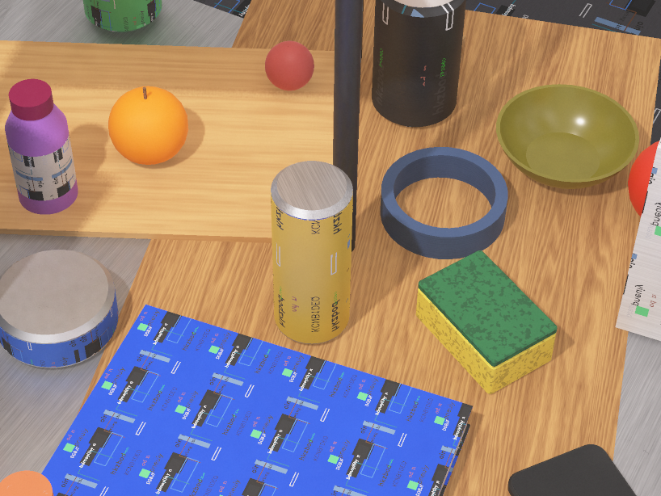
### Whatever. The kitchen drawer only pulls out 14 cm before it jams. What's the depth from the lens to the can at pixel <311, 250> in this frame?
approx. 97.1 cm

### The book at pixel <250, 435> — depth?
approx. 96.8 cm

